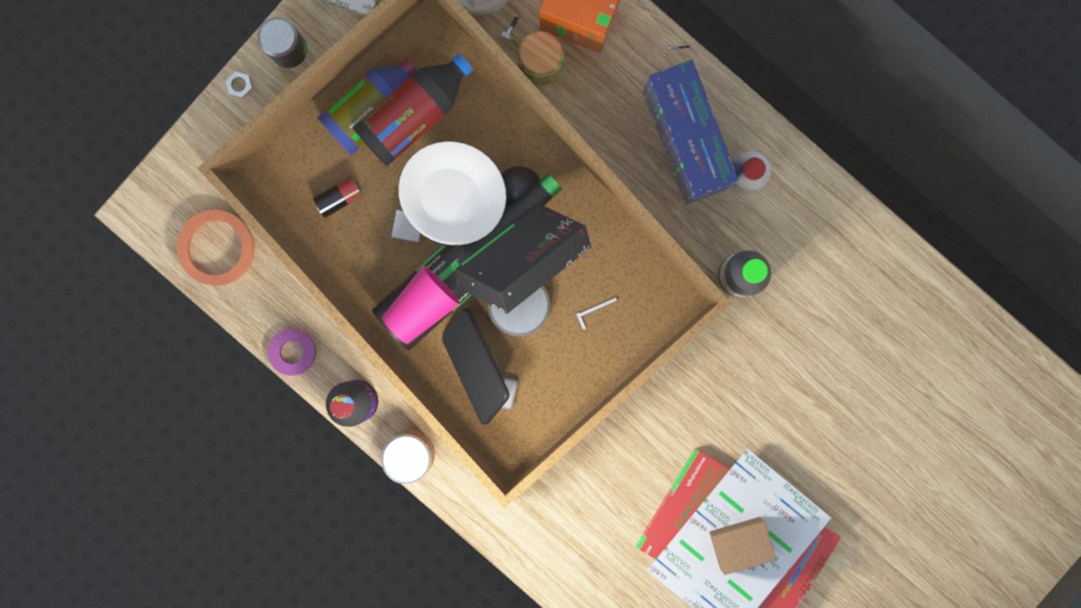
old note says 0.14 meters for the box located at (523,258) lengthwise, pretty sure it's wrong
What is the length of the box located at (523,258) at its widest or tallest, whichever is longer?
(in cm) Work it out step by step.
Depth ≈ 286.3 cm
Edge pixels: (474, 296), (572, 219)
Size in pixels = √((572 - 474)² + (296 - 219)²) = 125 px
Focal length ≈ 2180 px
Real size = depth · size in pixels / focal length = 286.3 · 125 / 2180 = 16.4 cm
